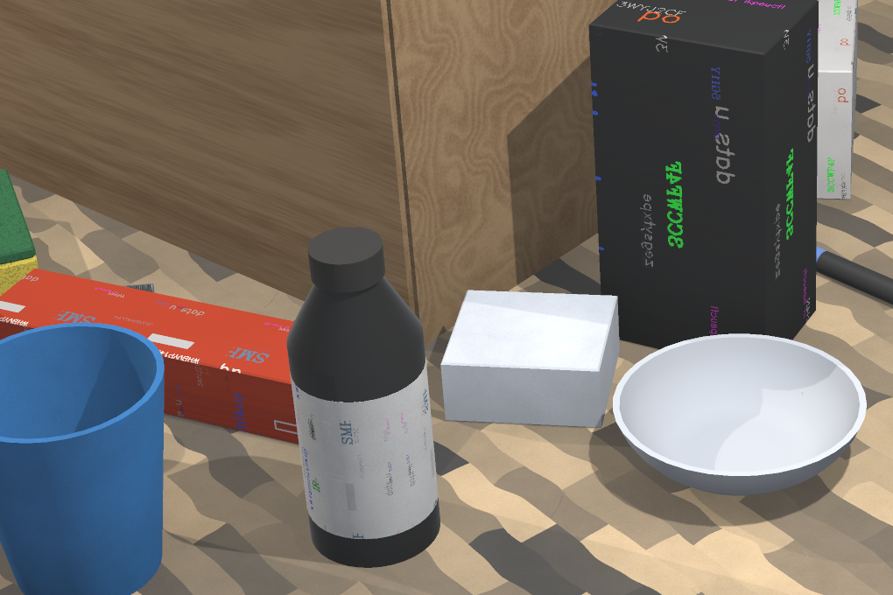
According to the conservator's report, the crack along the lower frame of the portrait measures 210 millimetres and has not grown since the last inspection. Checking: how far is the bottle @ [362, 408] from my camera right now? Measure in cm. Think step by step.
Physical size ~ 14.6 cm
Opposite edges: (341, 227), (381, 566)
Apparent size = sqrt((381 - 341)**2 + (566 - 227)**2) = 341 px
Focal length ~ 2240 px
Depth = focal length * physical size / apparent size = 2240 * 14.6 / 341 = 95.9 cm
